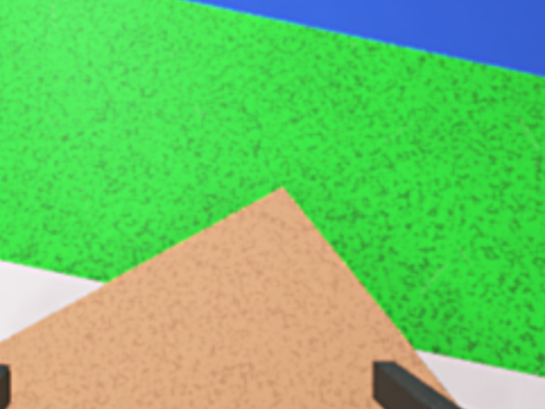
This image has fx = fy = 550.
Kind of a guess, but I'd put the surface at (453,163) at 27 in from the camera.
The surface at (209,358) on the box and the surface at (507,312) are 6.6 in apart.
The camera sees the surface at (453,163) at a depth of 14.6 in.
